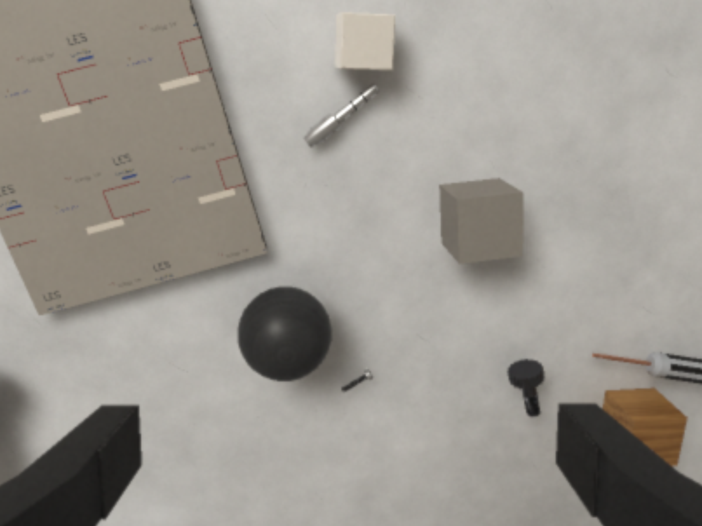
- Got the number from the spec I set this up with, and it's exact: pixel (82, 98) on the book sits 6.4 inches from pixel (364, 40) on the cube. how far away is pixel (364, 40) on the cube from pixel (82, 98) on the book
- 6.4 inches
